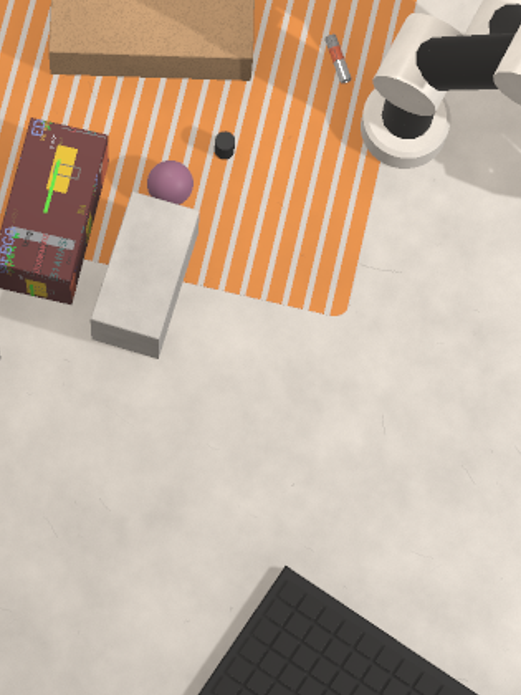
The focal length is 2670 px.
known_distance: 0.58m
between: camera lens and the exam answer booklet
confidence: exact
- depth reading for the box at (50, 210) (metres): 2.2
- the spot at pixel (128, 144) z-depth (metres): 2.3
